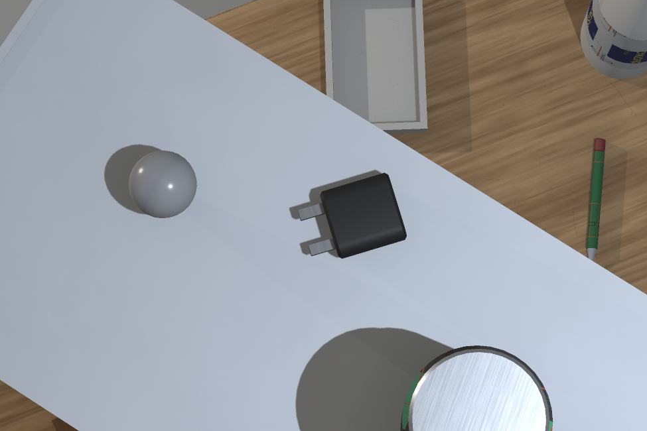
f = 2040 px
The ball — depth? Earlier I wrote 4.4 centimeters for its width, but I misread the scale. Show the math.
Physical span ≈ 3.9 cm
Edge pixels: (139, 208), (186, 160)
Span in the image = sqrt((186 - 139)^2 + (208 - 160)^2) = 67 px
Distance = focal length * physical span / span in the image = 2040 * 3.9 / 67 = 118.7 cm
